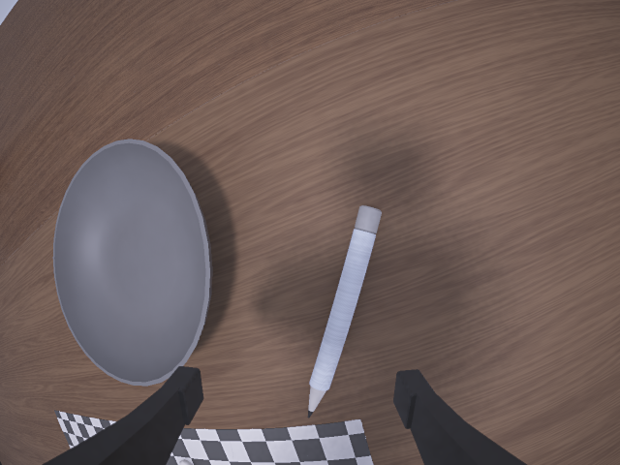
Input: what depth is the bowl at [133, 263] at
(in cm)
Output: 23.1 centimetres
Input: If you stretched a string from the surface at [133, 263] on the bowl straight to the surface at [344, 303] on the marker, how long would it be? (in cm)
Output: 17.3 centimetres
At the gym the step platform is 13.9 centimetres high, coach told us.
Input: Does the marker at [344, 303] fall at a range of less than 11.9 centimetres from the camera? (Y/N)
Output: N
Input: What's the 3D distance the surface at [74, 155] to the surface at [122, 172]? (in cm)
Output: 147.5 centimetres
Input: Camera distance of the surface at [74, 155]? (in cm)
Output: 123.7 centimetres
